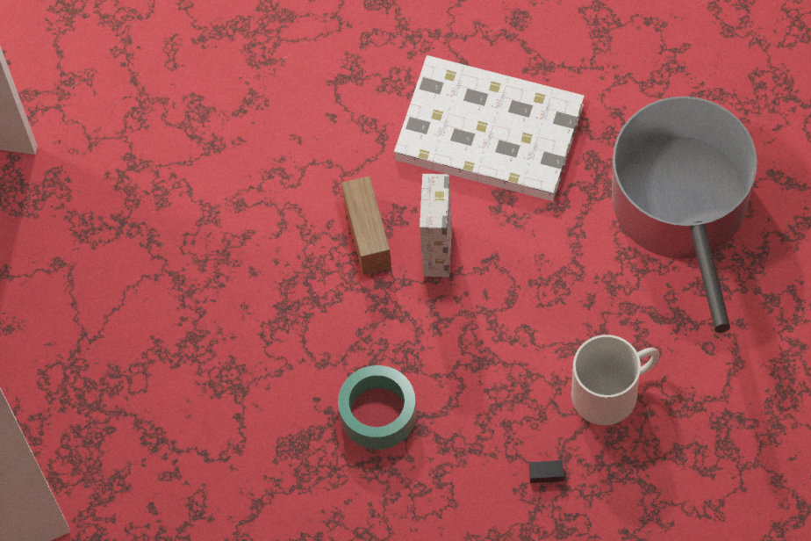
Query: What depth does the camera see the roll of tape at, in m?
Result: 3.55
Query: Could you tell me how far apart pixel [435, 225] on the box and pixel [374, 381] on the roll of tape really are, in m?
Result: 0.24
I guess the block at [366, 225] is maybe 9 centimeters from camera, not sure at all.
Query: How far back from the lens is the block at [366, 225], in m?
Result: 3.6
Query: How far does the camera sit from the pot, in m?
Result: 3.69
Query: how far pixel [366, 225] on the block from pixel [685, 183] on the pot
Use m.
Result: 0.46
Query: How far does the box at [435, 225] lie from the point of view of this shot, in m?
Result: 3.49
